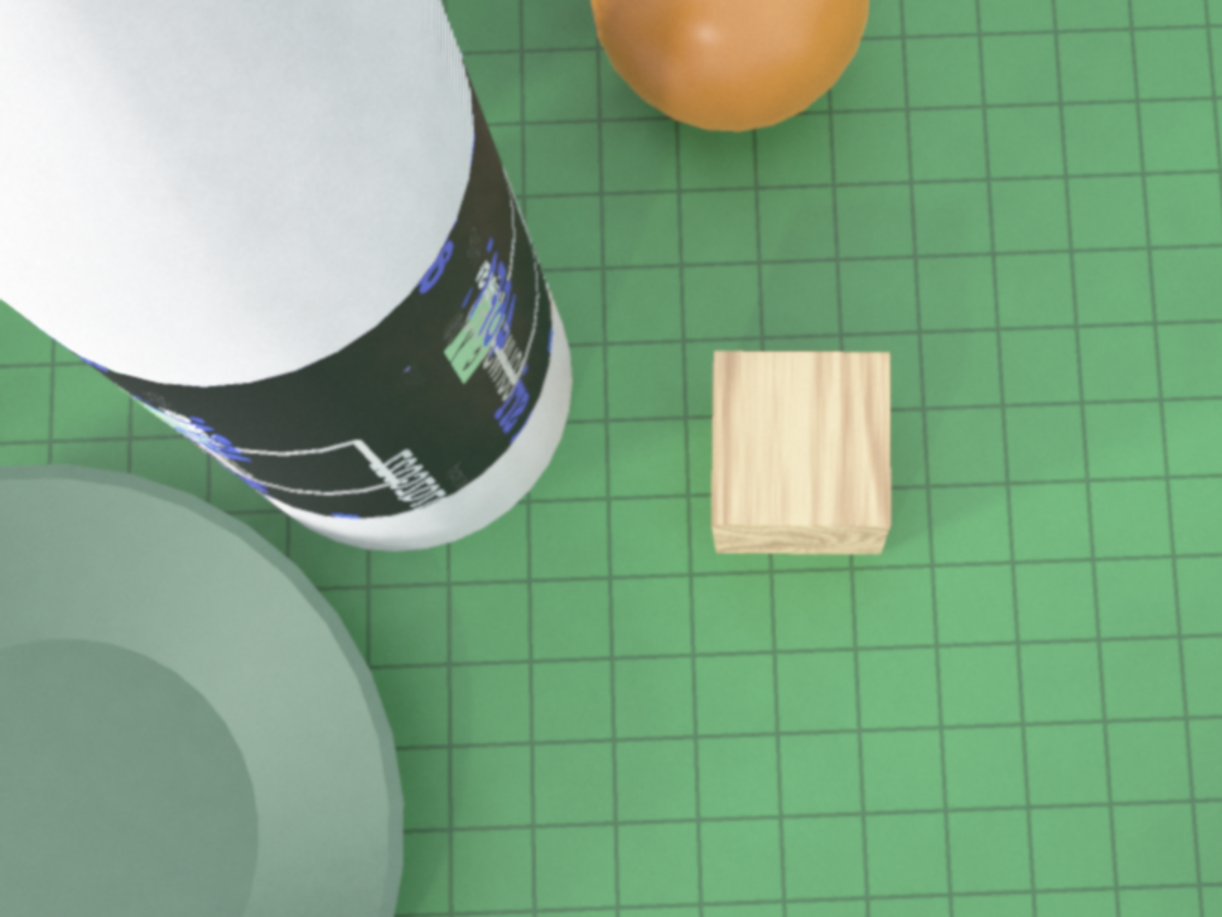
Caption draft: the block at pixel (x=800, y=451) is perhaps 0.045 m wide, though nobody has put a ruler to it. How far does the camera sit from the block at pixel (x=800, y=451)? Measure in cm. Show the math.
Physical span: about 3.5 cm
Edges: (713, 453), (888, 453)
Apparent span = 888 - 713 = 175 px
Focal length: about 2000 px
Distance = focal length * physical span / apparent span = 2000 * 3.5 / 175 = 40.0 cm
